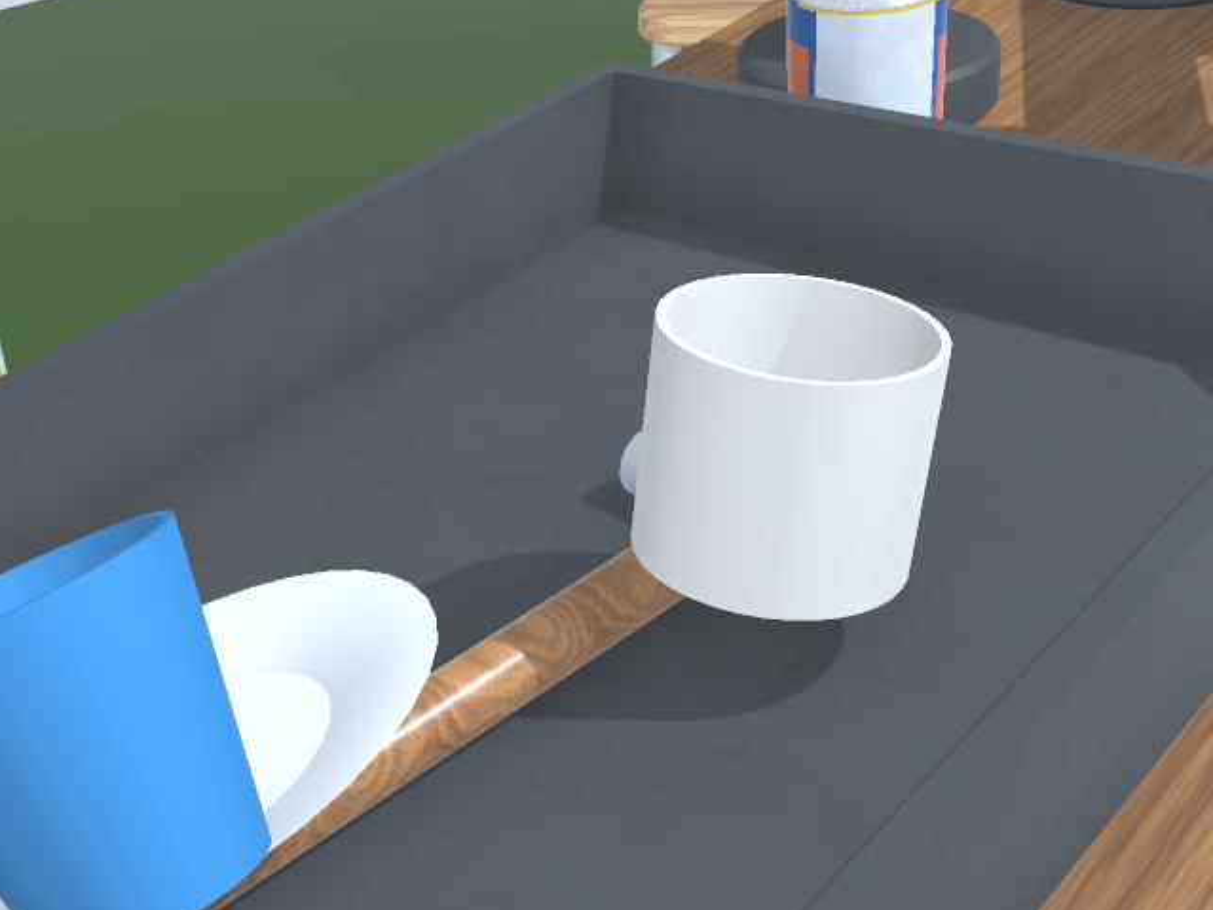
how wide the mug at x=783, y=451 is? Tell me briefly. Looks like 9 centimetres.
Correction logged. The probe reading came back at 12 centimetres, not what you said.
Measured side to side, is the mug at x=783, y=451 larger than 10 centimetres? Yes.
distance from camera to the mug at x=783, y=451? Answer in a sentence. It's 76 centimetres away.
